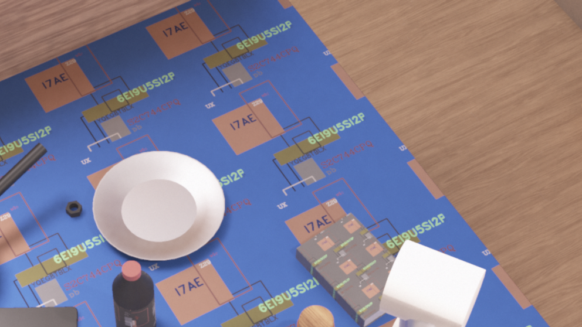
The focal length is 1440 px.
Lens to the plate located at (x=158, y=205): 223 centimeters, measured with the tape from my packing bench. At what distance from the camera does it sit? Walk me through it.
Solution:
Depth = 223.0 cm (given)
There's nothing to calculate: the depth is 223.0 cm.
